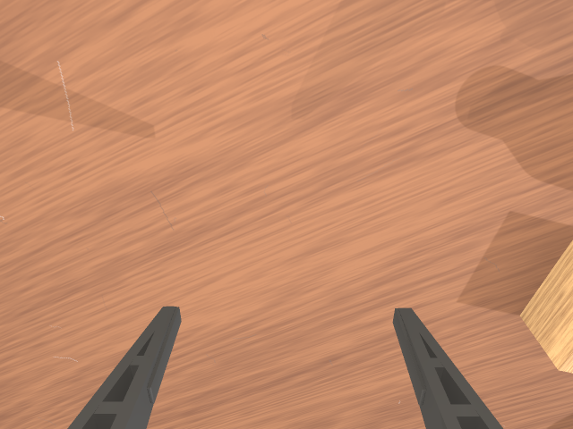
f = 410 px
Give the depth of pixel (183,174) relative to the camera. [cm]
22.6 centimeters
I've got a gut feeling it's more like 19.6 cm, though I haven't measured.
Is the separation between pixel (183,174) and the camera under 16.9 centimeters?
no
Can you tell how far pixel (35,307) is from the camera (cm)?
27.2 centimeters
